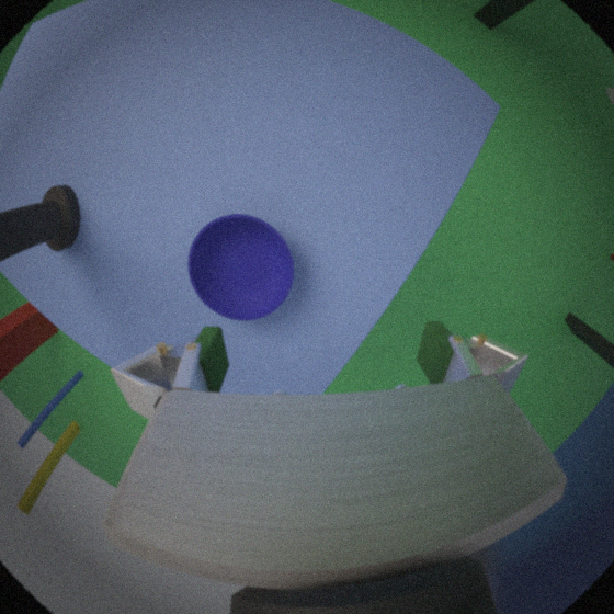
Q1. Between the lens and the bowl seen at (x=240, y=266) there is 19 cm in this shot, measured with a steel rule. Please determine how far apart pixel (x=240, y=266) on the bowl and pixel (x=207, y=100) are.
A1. Pixel (x=240, y=266) on the bowl and pixel (x=207, y=100) are 14.3 cm apart.

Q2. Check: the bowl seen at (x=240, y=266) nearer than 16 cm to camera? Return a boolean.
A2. false

